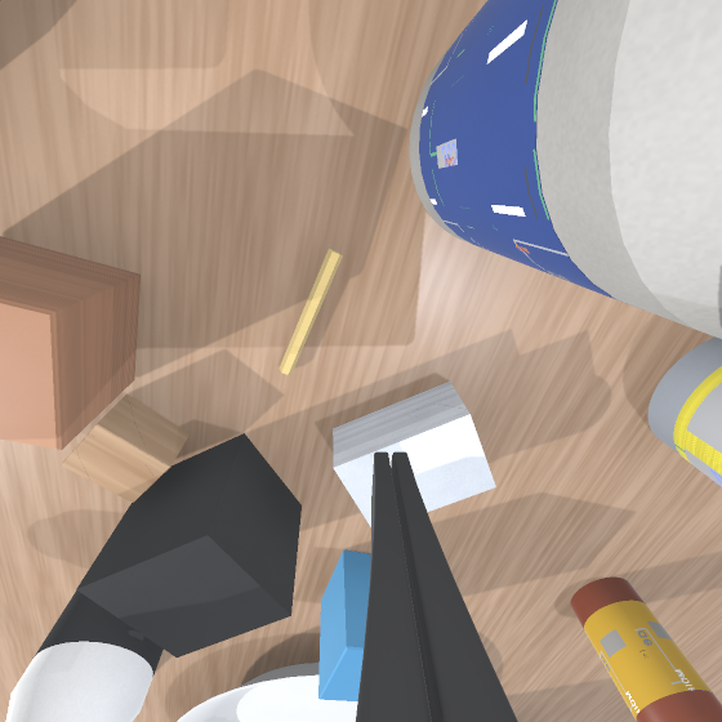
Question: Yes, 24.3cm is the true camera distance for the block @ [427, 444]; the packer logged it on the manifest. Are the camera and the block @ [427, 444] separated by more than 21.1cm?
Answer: Yes

